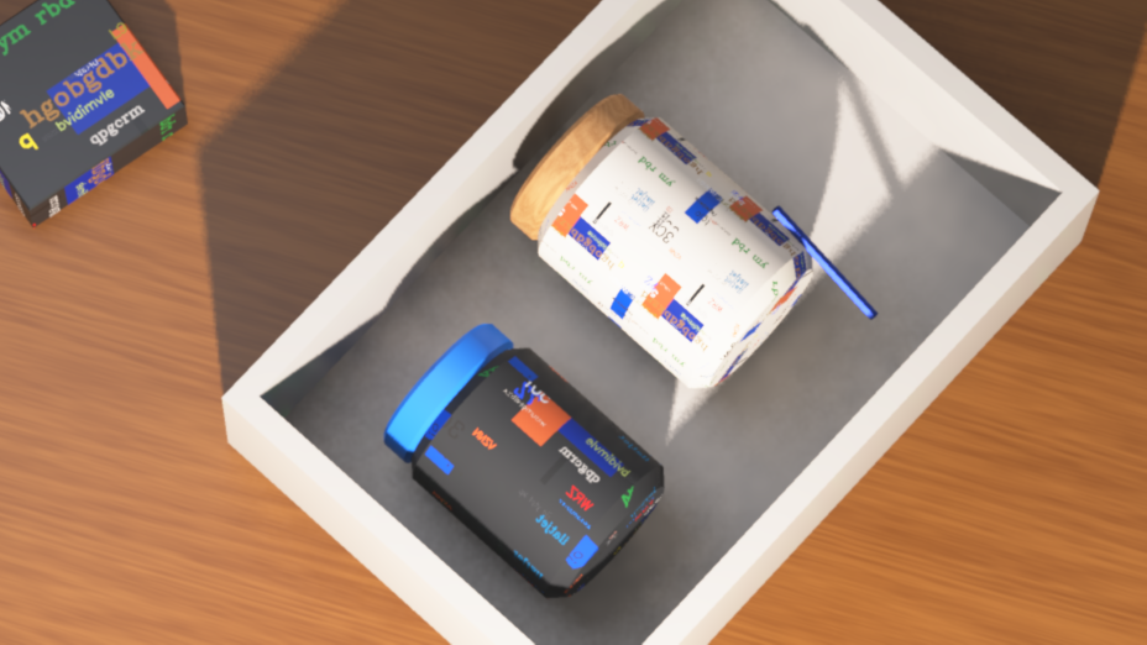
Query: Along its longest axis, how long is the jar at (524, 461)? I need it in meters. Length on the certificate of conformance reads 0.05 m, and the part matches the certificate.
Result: 0.05 m
